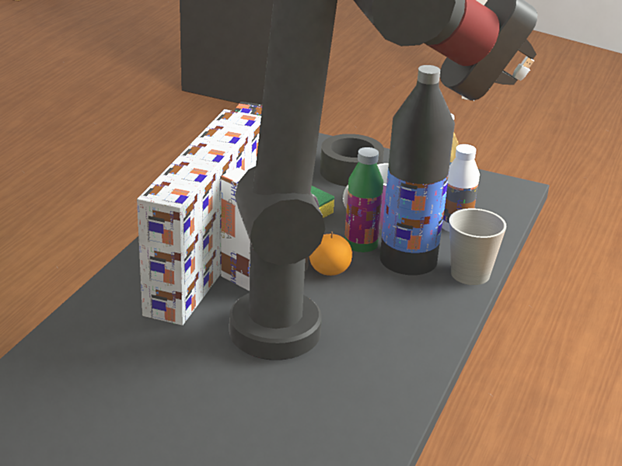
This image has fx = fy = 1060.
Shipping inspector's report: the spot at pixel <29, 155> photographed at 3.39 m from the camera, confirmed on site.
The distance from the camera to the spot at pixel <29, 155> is 3.39 m.
